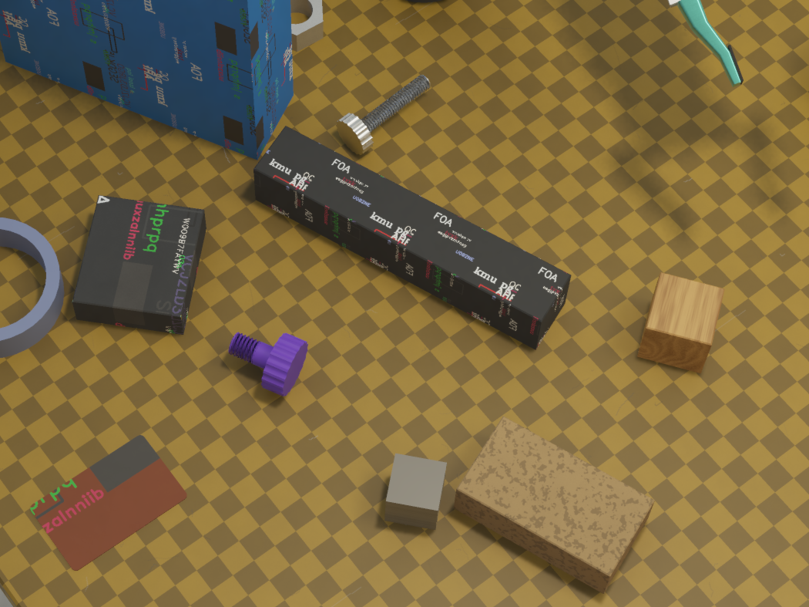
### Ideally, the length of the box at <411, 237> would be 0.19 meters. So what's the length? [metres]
That's around 0.22 meters.

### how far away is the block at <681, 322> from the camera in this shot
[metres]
Roughly 1.26 meters from the viewpoint.

